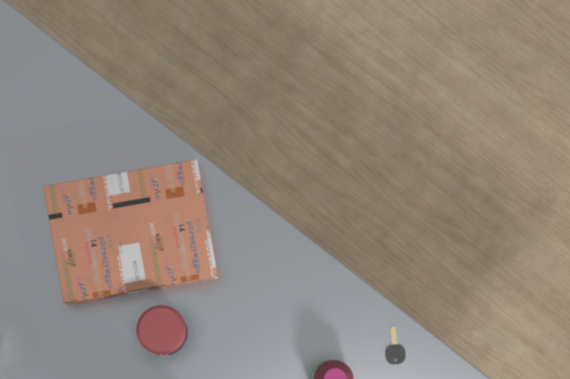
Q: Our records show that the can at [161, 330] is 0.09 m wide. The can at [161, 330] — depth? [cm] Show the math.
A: Real span ≈ 9.0 cm (given)
Edges: (143, 312), (180, 348)
Apparent span = √((180 − 143)² + (348 − 312)²) = 52 px
Focal length ≈ 1860 px
Distance = focal length × real span / apparent span = 1860 × 9.0 / 52 = 321.9 cm
